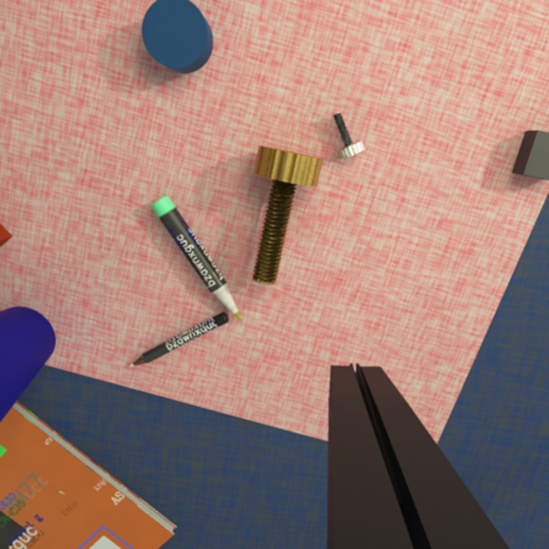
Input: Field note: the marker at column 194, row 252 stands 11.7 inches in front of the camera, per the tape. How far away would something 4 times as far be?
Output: Going by the figure you gave, it's 46.8 inches.
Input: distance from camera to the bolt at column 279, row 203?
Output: 10.9 inches.
